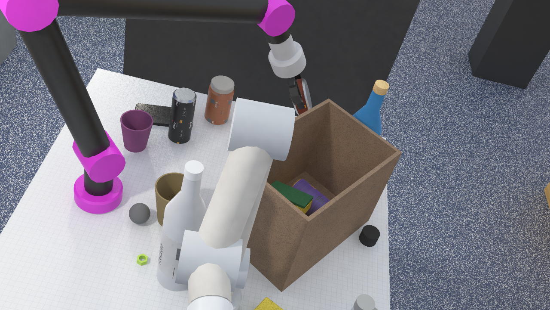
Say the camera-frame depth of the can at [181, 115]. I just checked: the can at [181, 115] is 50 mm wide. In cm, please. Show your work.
True span ≈ 5.0 cm (as stated)
Opposite edges: (170, 114), (193, 117)
Span in pixels = √((193 - 170)² + (117 - 114)²) = 23 px
Focal length ≈ 610 px
Depth = focal length × true span / span in pixels = 610 × 5.0 / 23 = 132.6 cm
